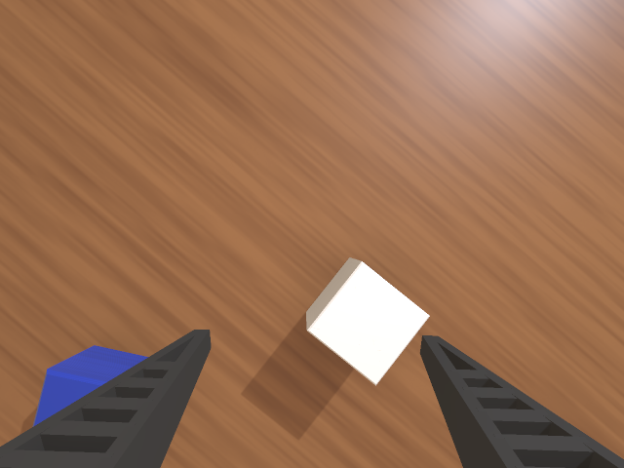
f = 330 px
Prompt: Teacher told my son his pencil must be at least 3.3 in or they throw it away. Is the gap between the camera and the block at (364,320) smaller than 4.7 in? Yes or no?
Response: No.

